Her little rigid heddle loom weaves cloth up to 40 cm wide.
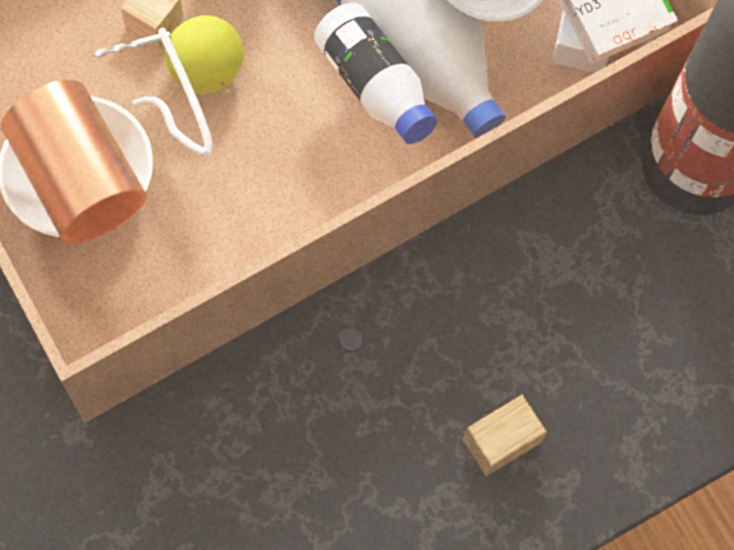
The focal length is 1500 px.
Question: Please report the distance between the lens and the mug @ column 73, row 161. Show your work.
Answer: True size ≈ 12.3 cm
Endpoints: (34, 91), (111, 230)
Size in pixels = √((111 − 34)² + (230 − 91)²) = 159 px
Distance = focal length × true size ÷ size in pixels = 1500 × 12.3 ÷ 159 = 116.0 cm
